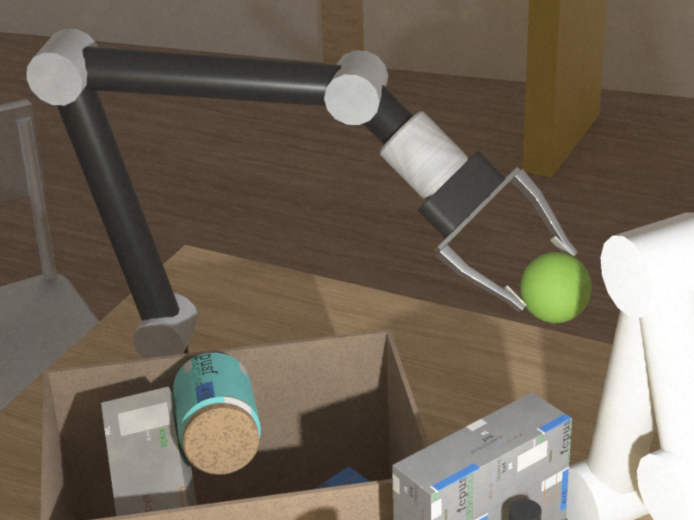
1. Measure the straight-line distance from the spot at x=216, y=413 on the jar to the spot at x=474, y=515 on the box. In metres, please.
~0.29 m
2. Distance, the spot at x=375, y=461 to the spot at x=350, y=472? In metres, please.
~0.13 m
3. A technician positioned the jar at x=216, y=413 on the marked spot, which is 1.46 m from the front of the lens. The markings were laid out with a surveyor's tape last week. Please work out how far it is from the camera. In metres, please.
1.46 m
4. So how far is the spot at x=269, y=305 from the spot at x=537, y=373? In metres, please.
~0.41 m
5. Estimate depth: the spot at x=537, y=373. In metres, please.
~1.91 m
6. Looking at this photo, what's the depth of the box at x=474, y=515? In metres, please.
~1.35 m
